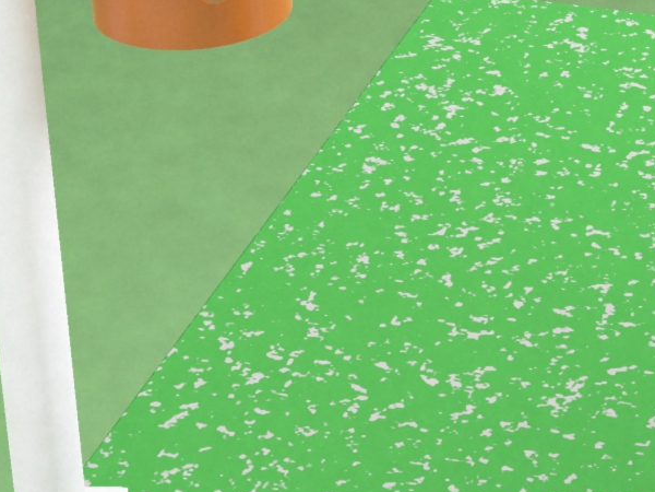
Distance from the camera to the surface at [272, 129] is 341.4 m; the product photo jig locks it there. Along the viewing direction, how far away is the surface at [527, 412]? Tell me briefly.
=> About 133.4 cm.
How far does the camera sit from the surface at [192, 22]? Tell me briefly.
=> I'd say 108 cm.
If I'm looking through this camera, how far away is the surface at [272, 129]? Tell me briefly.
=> 341.4 m can't be right. It looks like about 341.4 cm.
